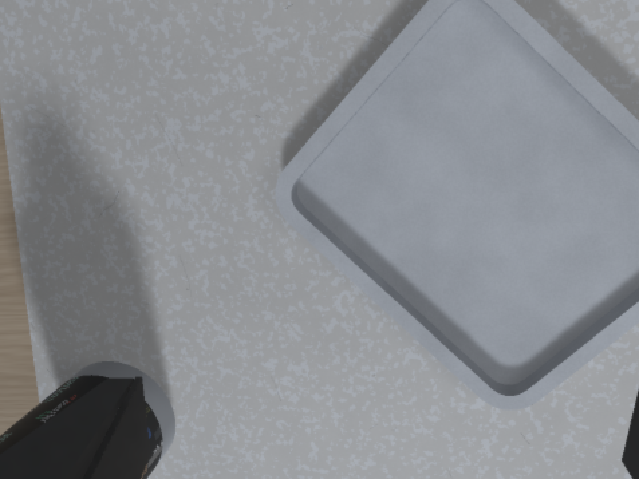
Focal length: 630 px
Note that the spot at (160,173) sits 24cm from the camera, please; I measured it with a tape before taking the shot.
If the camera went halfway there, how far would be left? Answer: 12cm
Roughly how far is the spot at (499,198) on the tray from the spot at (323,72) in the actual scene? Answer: around 7.3cm
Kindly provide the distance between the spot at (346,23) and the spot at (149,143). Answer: around 8.5cm
